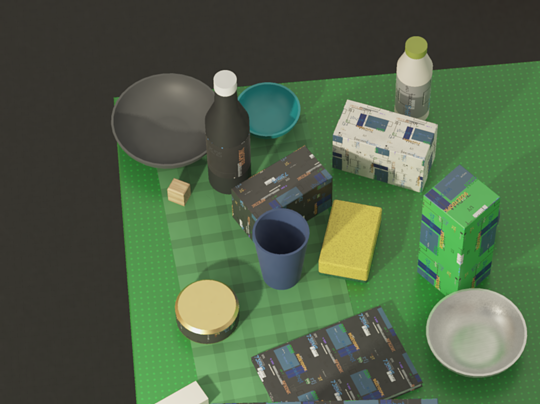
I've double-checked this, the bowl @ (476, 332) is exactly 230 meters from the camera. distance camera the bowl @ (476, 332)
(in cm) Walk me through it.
230 meters can't be right, so I'll go by the picture.
Physical size ~ 12.8 cm
Endpoints: (442, 299), (510, 366)
Size in the image = sqrt((510 - 442)**2 + (366 - 299)**2) = 95 px
Focal length ~ 2240 px
Distance = focal length * physical size / size in the image = 2240 * 12.8 / 95 = 301.8 cm
